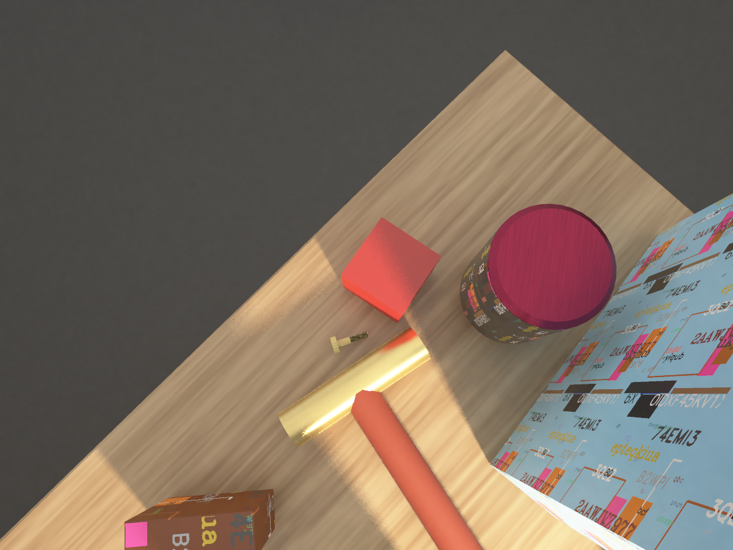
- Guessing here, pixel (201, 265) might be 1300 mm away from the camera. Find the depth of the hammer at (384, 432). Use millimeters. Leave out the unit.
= 412
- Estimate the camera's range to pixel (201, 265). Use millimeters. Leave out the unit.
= 1403
